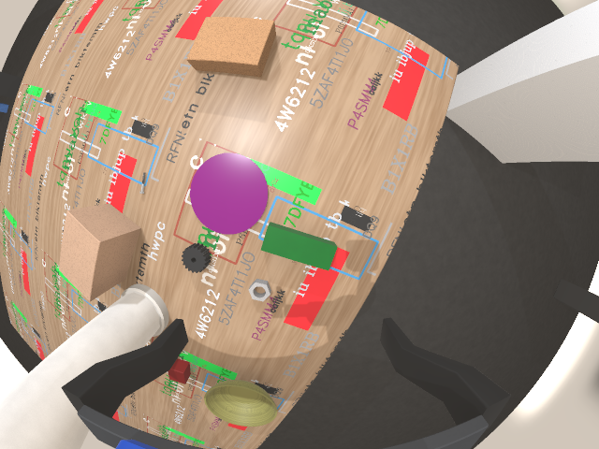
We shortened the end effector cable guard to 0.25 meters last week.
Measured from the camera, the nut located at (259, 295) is 0.31 meters away.
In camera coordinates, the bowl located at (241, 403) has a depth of 0.35 meters.
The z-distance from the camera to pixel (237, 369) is 0.34 meters.
